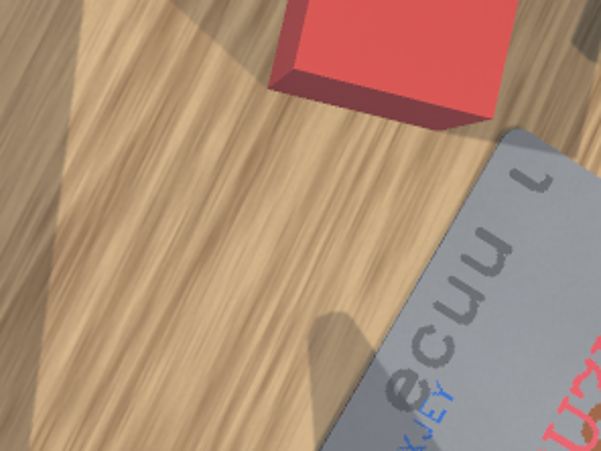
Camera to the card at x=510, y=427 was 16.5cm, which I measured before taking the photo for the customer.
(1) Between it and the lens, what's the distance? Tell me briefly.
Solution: 16.5cm.
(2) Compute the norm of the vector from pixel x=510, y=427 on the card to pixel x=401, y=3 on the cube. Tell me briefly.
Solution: I get 6.5cm.
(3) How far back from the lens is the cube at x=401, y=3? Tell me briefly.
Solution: That's 13.6cm.
